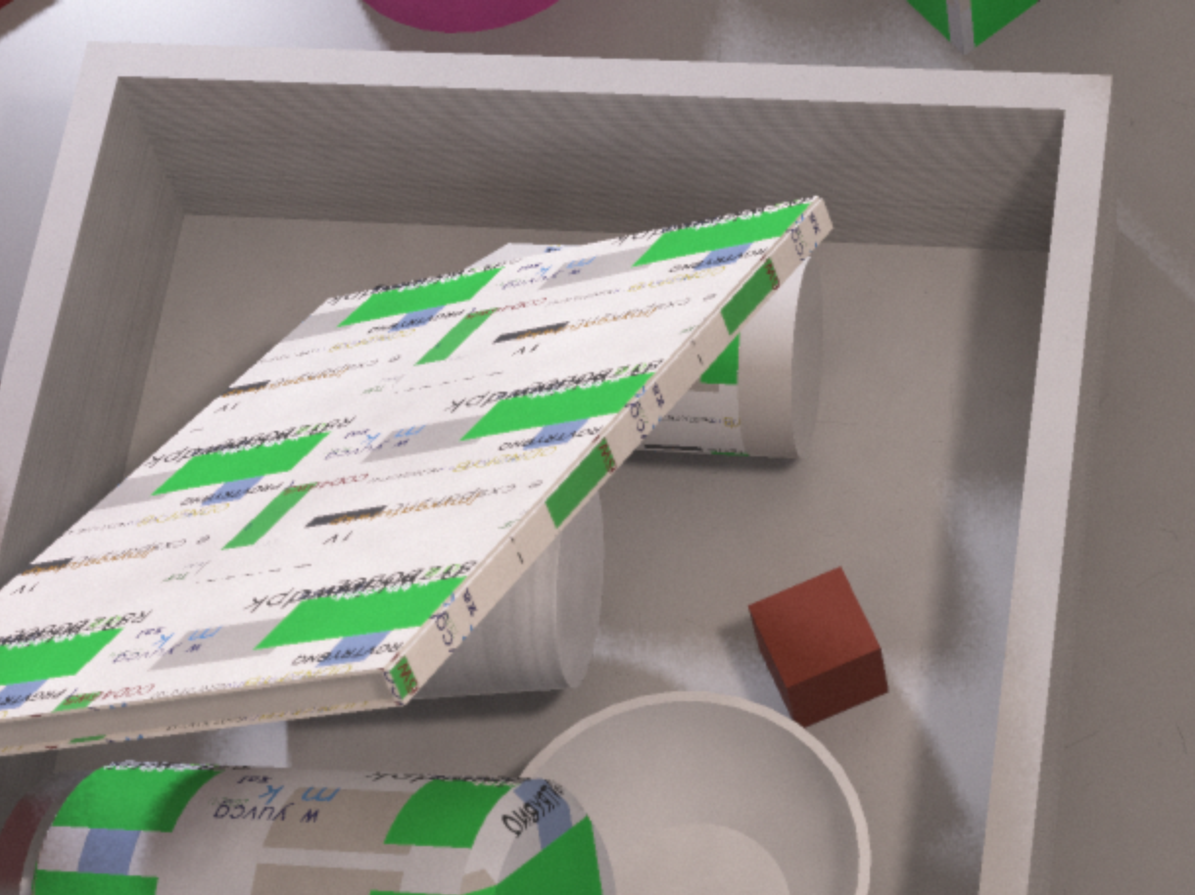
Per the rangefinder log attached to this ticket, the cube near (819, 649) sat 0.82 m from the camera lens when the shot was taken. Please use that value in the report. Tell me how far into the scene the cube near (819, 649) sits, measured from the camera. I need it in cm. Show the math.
Distance from the camera = 82.0 cm (as stated)
Answer: 82.0 cm
